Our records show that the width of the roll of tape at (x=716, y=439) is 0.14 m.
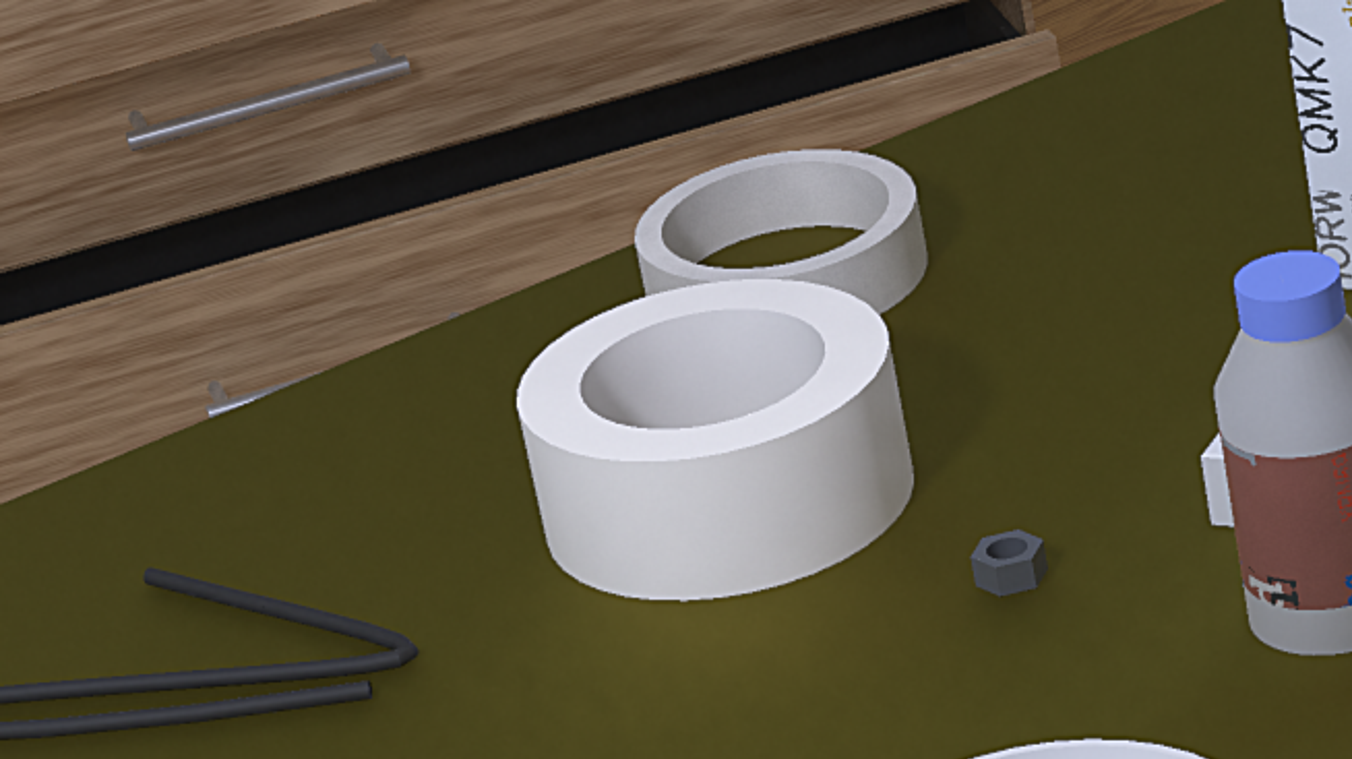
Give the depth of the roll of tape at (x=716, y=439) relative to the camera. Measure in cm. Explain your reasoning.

Actual size = 14.0 cm (as stated)
Endpoints: (532, 474), (900, 406)
Apparent size = √((900 - 532)² + (474 - 406)²) = 374 px
Focal length ≈ 6100 px
Distance from the camera = focal length × actual size / apparent size = 6100 × 14.0 / 374 = 228.3 cm
